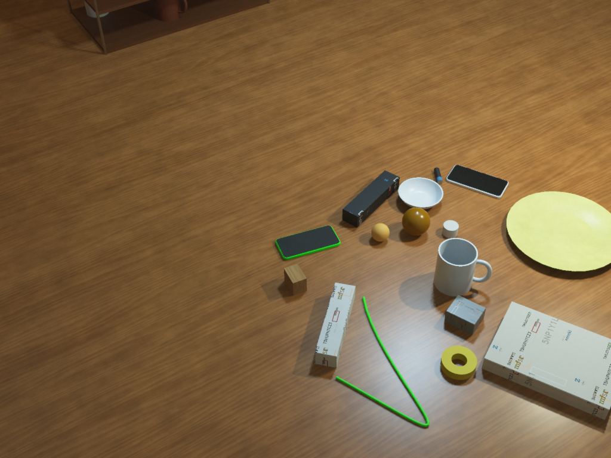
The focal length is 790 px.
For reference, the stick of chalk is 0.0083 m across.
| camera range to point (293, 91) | 2.3 m. |
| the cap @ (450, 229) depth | 1.85 m. |
